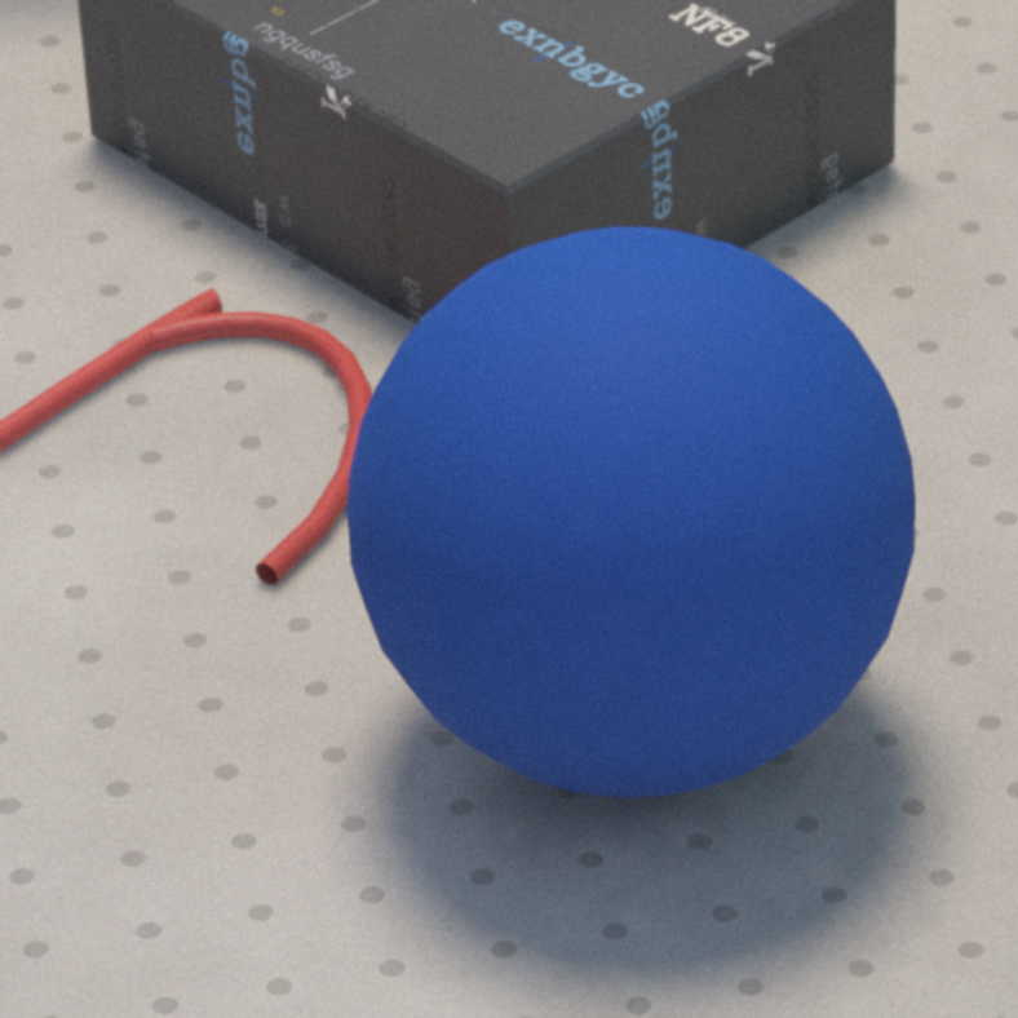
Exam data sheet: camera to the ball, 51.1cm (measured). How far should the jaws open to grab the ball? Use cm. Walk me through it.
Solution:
Depth = 51.1 cm (given)
Opposite edges: (346, 512), (915, 512)
Size in the image = 915 - 346 = 569 px
Focal length: about 5150 px
Physical size = depth * size in the image / focal length = 51.1 * 569 / 5150 = 5.6 cm
